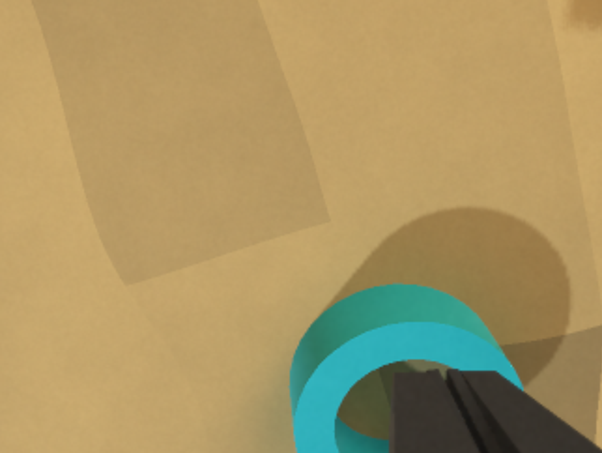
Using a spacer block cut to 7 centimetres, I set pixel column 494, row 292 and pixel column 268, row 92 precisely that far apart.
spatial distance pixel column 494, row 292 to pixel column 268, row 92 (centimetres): 7
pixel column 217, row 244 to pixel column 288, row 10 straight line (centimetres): 5
